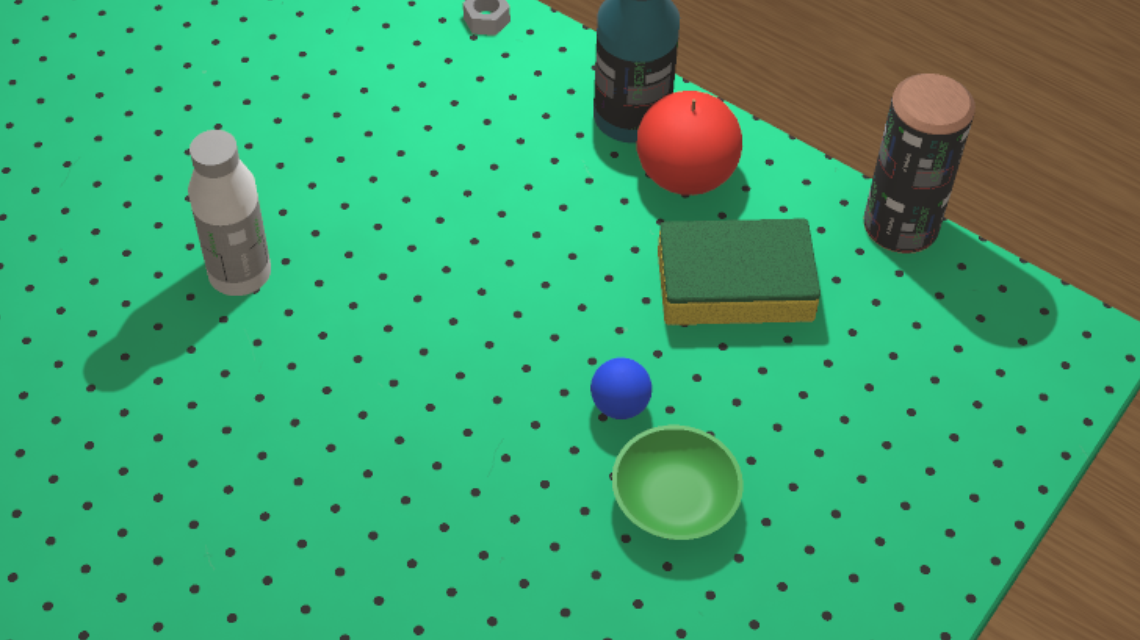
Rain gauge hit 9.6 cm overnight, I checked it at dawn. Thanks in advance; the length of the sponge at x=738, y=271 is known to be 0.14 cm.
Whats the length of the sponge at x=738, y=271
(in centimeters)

Roughly 10.5 cm. The 0.14 cm figure must have the wrong number or unit.

